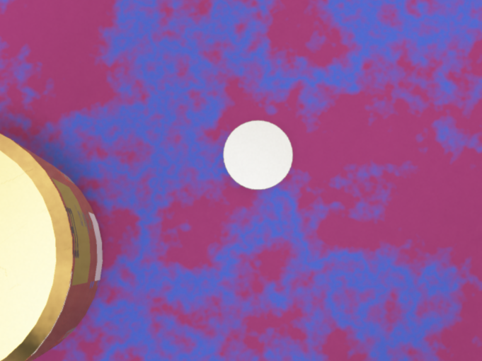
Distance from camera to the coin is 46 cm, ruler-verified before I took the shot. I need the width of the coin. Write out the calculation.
Depth: about 46.0 cm (from the question)
Endpoints: (233, 130), (282, 179)
Span in pixels = sqrt((282 - 233)^2 + (179 - 130)^2) = 69 px
Focal length: about 1260 px
Real span = depth * span in pixels / focal length = 46.0 * 69 / 1260 = 2.5 cm
